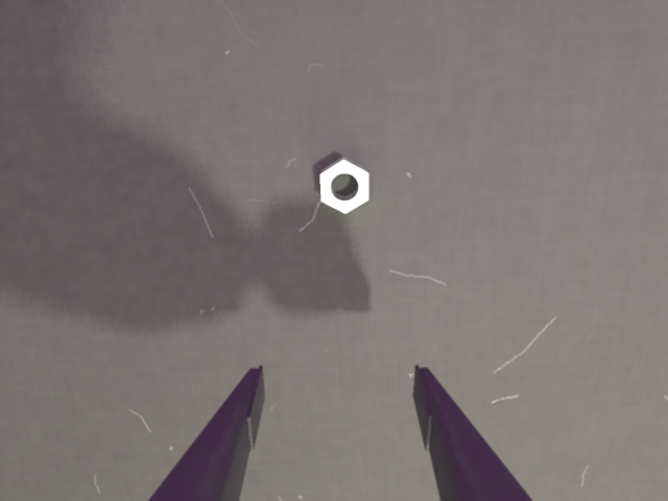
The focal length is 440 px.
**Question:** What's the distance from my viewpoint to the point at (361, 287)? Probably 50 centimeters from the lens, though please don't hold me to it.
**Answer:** I'd estimate 17.5 centimeters.

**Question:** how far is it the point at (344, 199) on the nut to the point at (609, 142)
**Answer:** Estimated: 9.3 centimeters.

